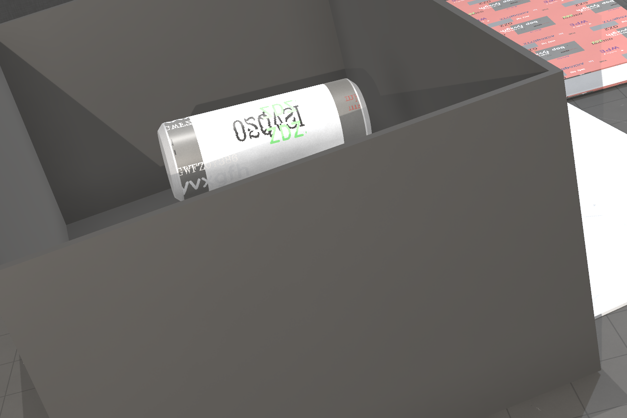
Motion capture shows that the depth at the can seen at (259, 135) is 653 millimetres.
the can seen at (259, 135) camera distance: 653 millimetres
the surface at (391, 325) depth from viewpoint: 480 millimetres
